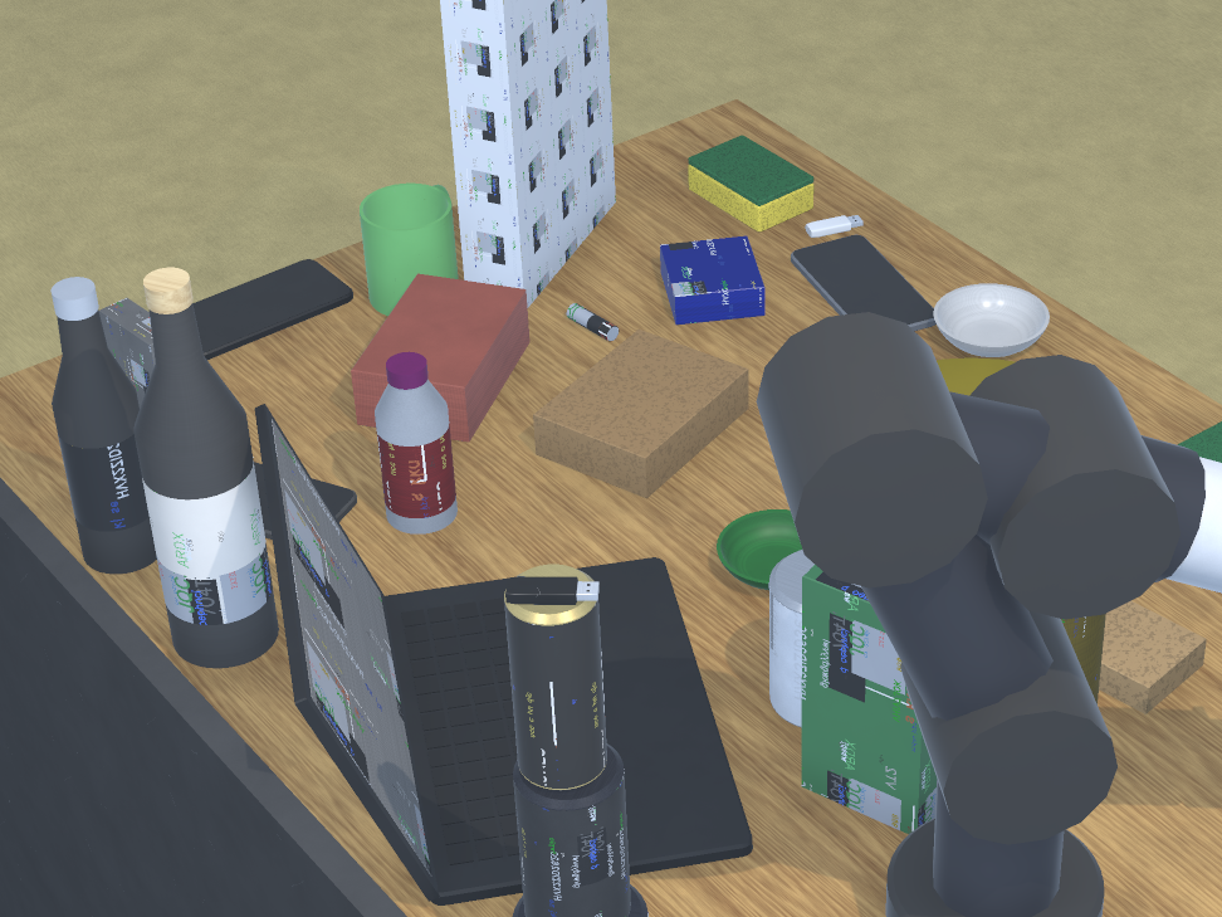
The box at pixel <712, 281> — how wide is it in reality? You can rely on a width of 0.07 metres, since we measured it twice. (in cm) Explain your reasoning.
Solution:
True size ≈ 7.0 cm (from the question)
No estimate is needed, so the answer is 7.0 cm.
